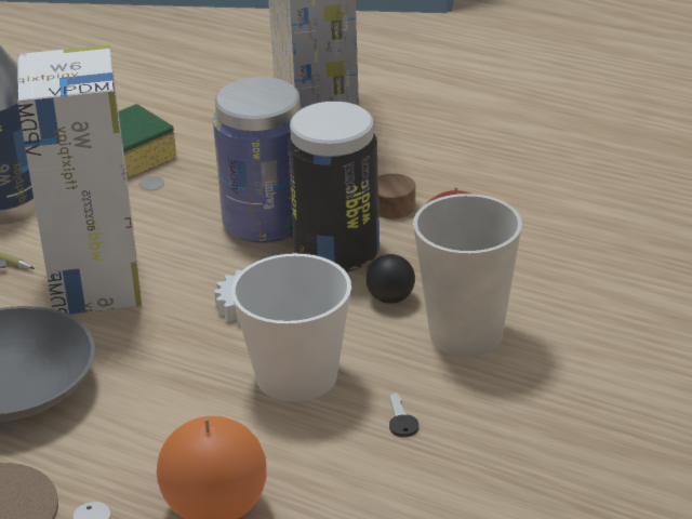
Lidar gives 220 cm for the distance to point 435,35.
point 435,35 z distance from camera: 220 cm
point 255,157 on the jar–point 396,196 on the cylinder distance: 18 cm
